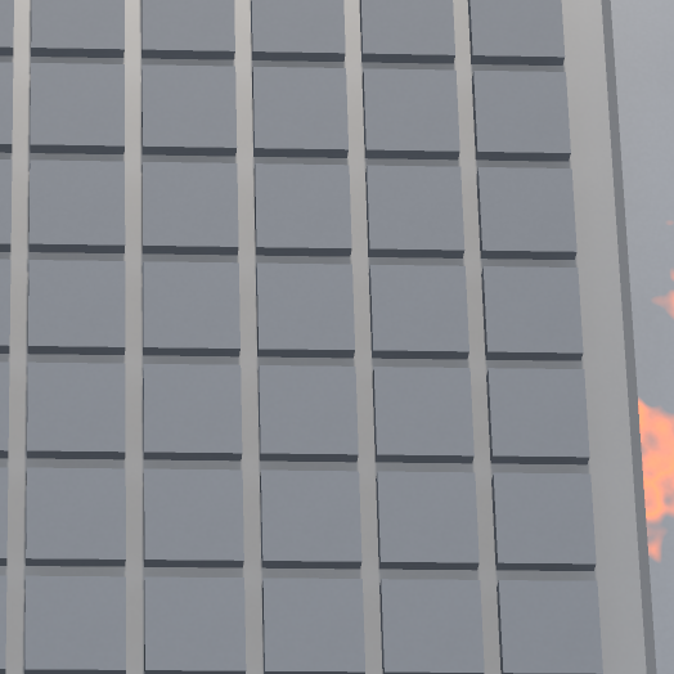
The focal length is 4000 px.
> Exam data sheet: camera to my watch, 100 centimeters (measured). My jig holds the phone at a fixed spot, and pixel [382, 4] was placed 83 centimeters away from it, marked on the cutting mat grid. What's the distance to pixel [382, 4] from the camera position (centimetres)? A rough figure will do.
The depth of pixel [382, 4] is 83 centimeters.
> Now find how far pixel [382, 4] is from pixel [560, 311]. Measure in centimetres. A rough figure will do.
Taking depth into account, pixel [560, 311] and pixel [382, 4] are 8 centimeters apart.
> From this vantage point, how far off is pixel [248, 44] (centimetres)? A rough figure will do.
The depth at pixel [248, 44] is 83 centimeters.
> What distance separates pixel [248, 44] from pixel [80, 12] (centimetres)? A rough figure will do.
From pixel [248, 44] to pixel [80, 12] it is 4 centimeters.
